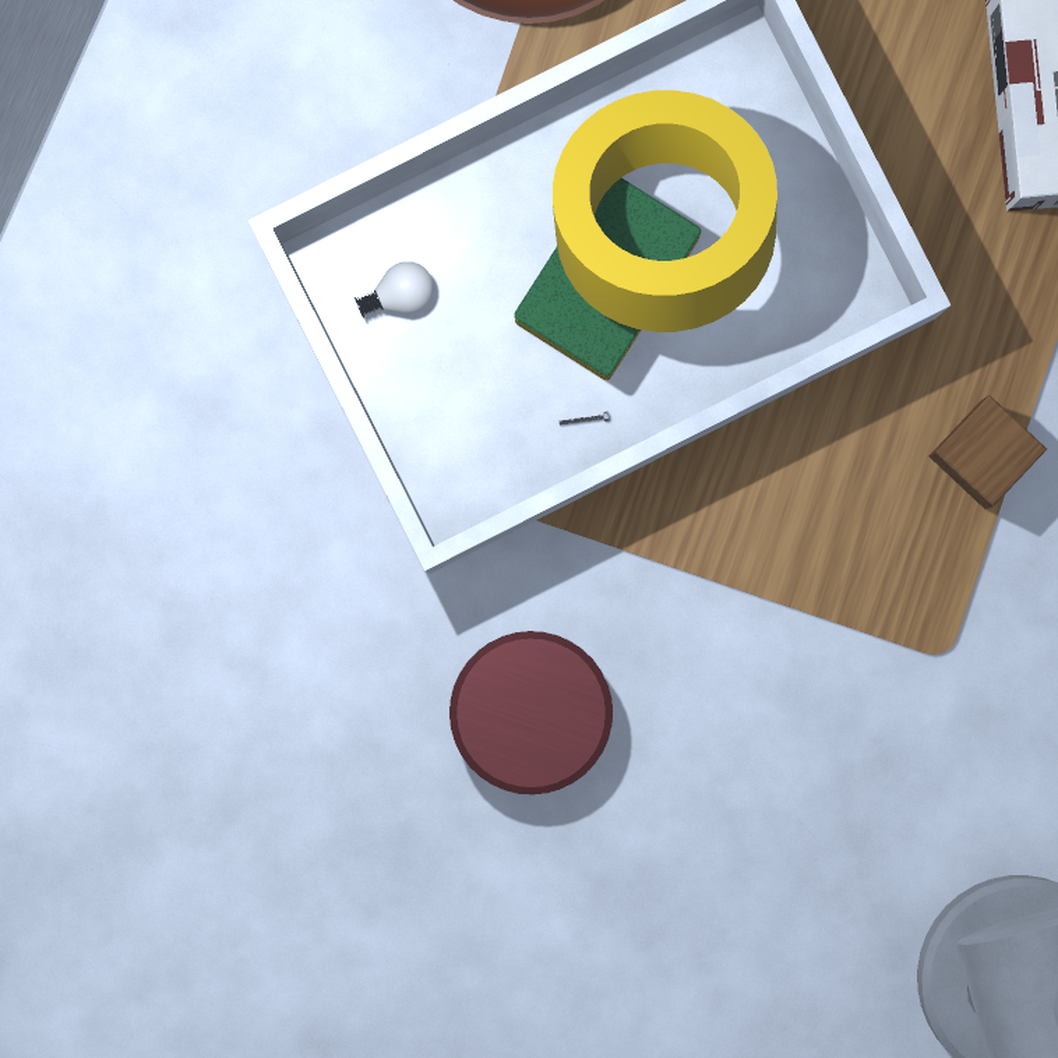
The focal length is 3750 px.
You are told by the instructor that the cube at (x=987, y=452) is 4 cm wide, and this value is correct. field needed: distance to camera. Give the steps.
Actual size ≈ 4.0 cm (your figure)
Opposite edges: (958, 424), (1017, 480)
Size in pixels = sqrt((1017 - 958)^2 + (480 - 424)^2) = 81 px
Depth = focal length * actual size / size in pixels = 3750 * 4.0 / 81 = 185.2 cm
